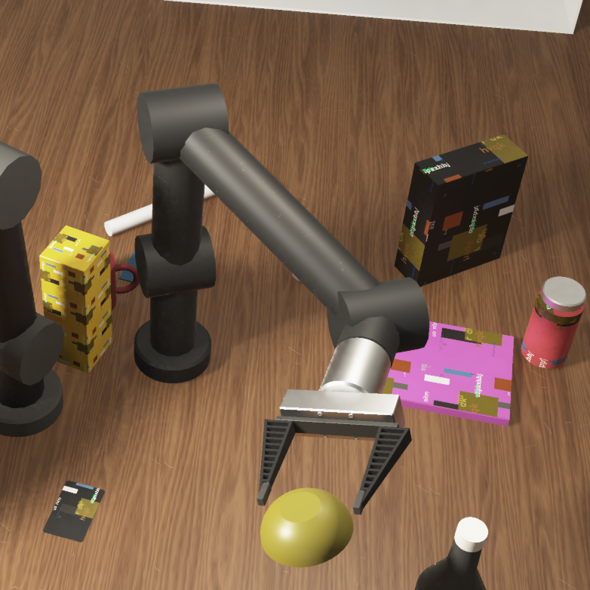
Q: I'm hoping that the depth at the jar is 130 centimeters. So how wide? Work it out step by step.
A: Distance ≈ 171.2 cm
Edges: (531, 315), (576, 329)
Span in pixels = sqrt((576 - 531)^2 + (329 - 315)^2) = 47 px
Focal length ≈ 1200 px
Physical span = distance * span in pixels / focal length = 171.2 * 47 / 1200 = 6.7 cm
